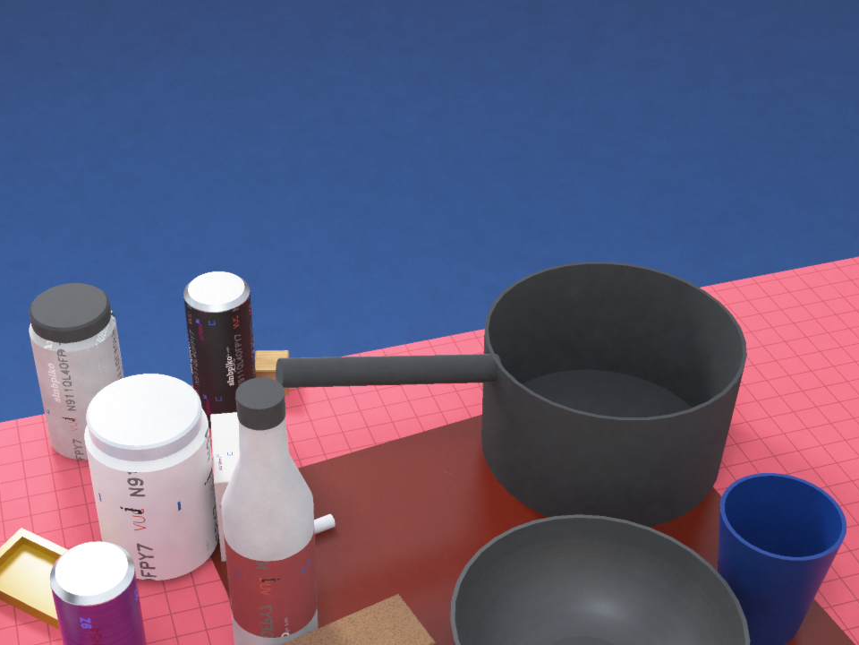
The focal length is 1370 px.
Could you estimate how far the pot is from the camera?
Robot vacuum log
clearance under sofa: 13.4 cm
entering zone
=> Depth: 120.1 cm.
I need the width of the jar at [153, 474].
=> 8.6 cm or so.
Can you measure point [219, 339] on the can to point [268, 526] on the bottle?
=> ~25.8 cm
